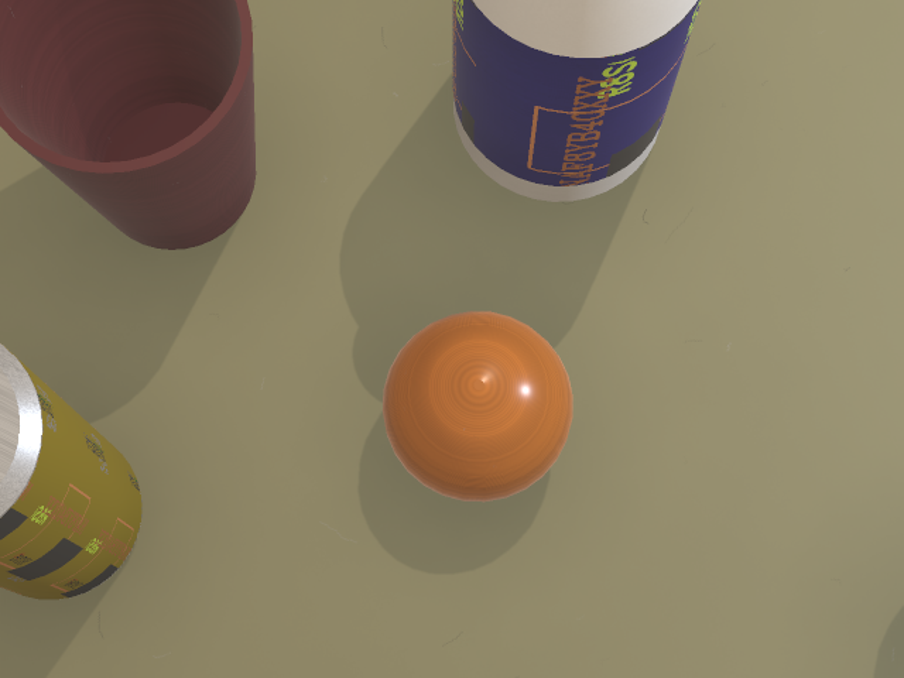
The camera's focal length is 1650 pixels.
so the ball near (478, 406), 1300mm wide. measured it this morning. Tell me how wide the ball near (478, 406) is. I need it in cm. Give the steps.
1300mm can't be right, so I'll go by the picture.
Distance from the camera: about 47.5 cm
Endpoints: (383, 406), (572, 406)
Apparent size = 572 - 383 = 189 px
Actual size = distance from the camera * apparent size / focal length = 47.5 * 189 / 1650 = 5.4 cm
